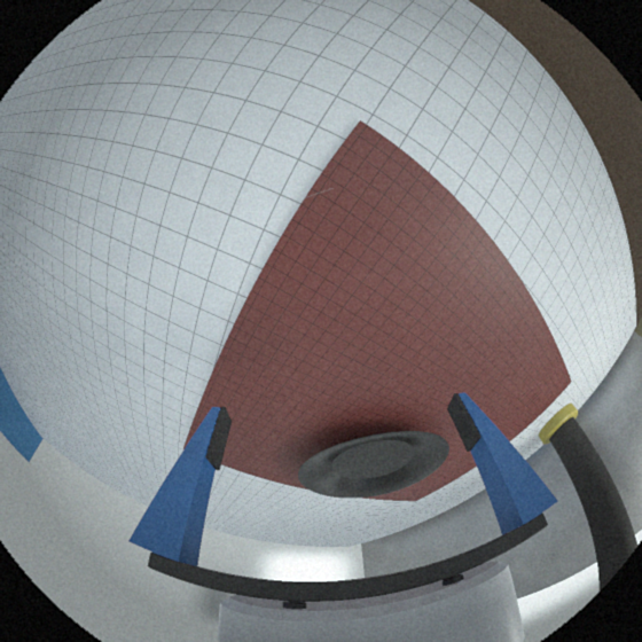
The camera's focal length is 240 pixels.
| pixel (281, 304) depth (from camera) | 0.141 m |
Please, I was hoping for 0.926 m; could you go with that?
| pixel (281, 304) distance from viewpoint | 0.141 m |
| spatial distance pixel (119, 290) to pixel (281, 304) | 0.125 m |
